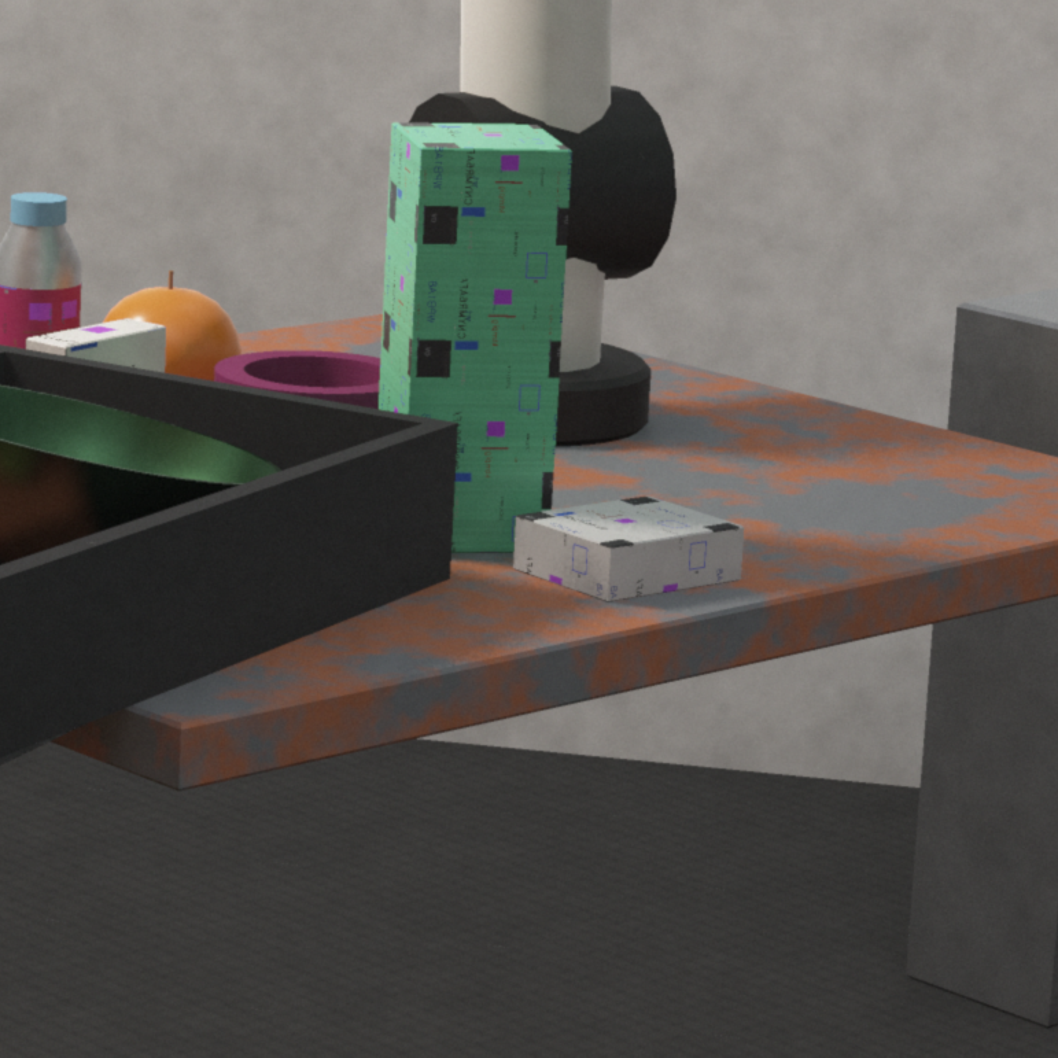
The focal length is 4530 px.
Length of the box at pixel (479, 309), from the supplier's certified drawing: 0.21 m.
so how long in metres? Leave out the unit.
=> 0.21
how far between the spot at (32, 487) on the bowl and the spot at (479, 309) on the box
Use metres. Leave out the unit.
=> 0.29
